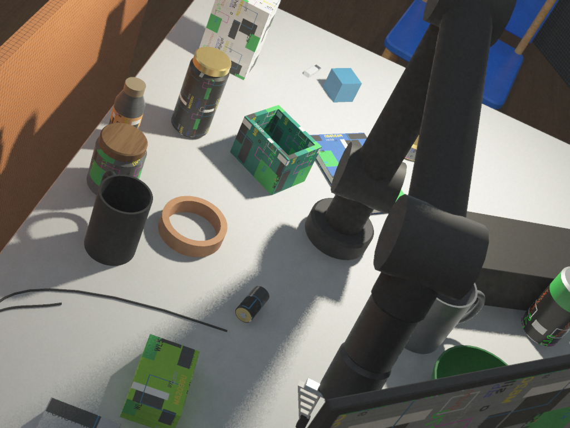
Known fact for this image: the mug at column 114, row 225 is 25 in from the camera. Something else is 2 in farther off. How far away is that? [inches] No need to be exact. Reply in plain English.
That would be 27 in.
